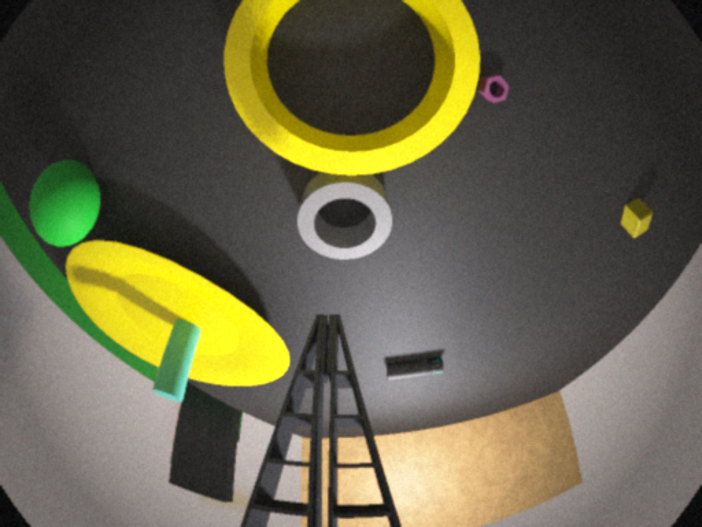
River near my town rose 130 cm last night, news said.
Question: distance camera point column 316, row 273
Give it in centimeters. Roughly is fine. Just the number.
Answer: 18

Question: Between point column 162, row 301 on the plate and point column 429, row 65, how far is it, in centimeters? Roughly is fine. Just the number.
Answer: 27

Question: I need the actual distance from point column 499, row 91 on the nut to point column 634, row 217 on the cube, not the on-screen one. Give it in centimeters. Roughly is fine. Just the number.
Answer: 19

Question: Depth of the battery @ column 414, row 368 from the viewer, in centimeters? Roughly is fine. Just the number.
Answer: 29

